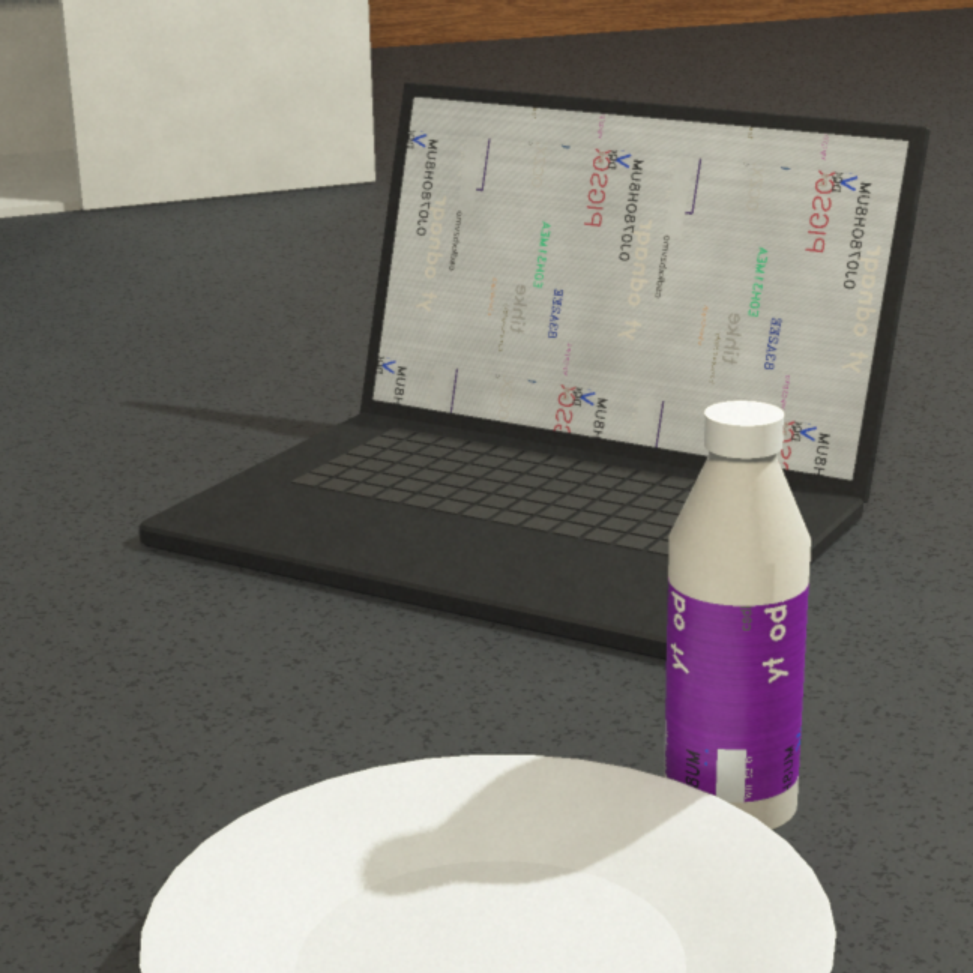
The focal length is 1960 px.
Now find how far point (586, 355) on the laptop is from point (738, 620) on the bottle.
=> 46.1cm.
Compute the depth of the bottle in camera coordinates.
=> 74.9cm.
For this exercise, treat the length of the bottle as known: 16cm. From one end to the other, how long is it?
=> 16cm.
